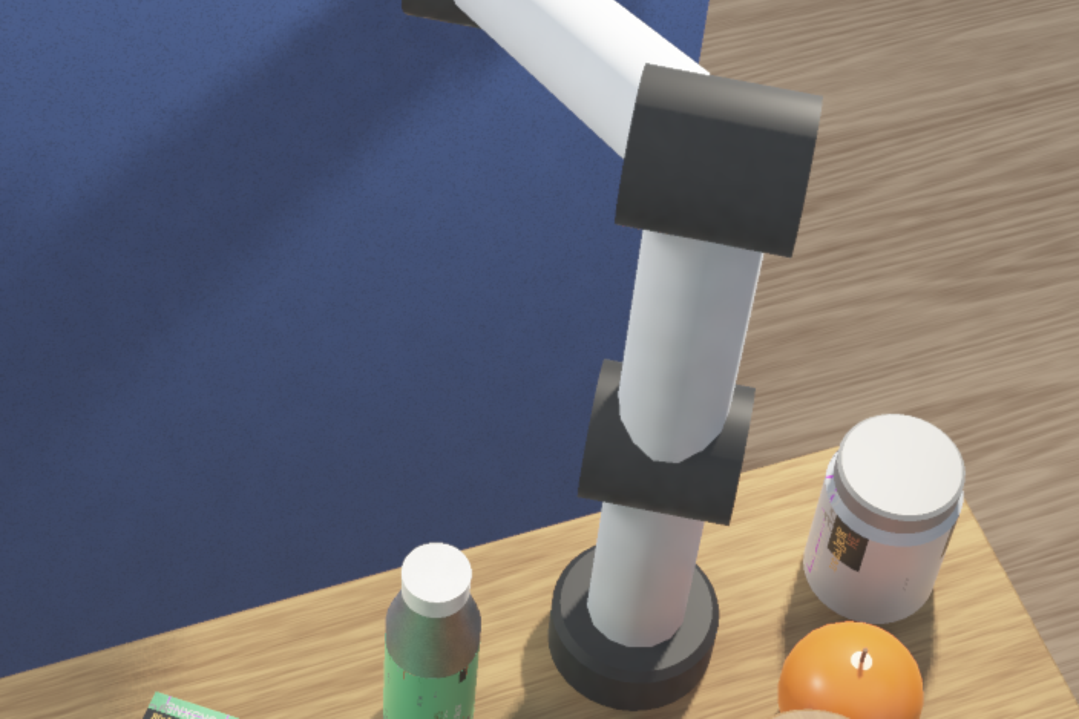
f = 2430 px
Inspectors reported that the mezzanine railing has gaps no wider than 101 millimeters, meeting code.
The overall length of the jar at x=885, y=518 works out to 108 millimeters.
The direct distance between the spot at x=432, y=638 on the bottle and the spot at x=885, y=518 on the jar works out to 225 millimeters.
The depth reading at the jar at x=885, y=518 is 1141 millimeters.
